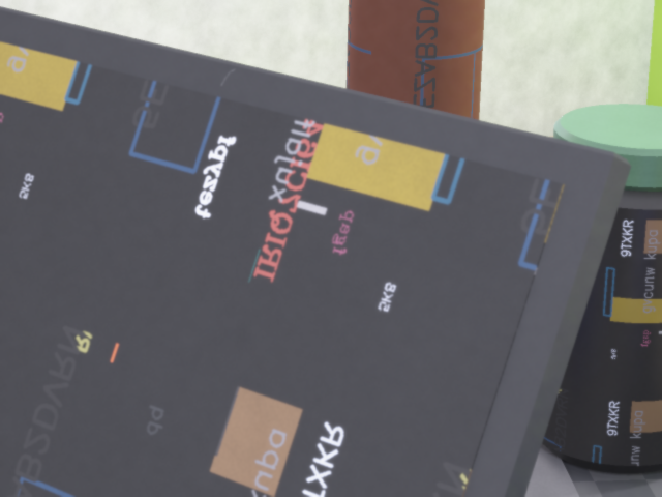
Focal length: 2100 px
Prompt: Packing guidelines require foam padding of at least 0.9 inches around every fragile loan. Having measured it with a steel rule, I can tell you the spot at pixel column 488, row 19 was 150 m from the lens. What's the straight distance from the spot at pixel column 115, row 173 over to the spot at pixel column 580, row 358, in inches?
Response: About 11.1 inches

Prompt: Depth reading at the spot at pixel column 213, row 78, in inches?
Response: About 19.1 inches

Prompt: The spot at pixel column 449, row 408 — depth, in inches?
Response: About 17 inches

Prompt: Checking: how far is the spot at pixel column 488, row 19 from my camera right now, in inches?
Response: It looks closer to 154.3 inches, so I'd double-check that 150 m.

